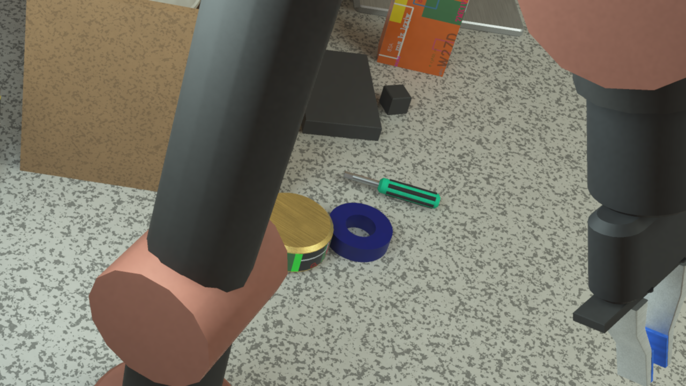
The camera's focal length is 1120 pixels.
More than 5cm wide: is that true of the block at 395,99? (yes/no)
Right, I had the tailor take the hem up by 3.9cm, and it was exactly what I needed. no
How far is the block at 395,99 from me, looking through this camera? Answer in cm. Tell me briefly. Relative to the camera, the block at 395,99 sits at a depth of 131cm.
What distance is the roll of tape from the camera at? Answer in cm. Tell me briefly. In camera coordinates, the roll of tape has a depth of 117cm.
